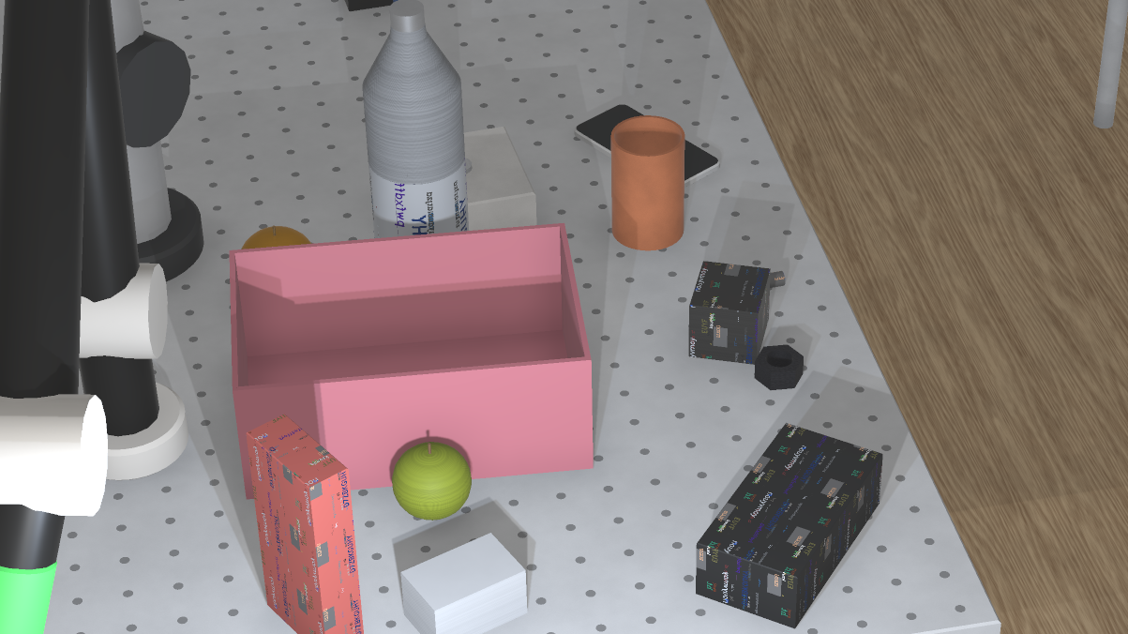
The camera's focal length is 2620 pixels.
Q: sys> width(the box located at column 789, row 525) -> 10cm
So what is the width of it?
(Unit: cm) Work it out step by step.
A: Actual span = 10.0 cm (given)
Answer: 10.0 cm
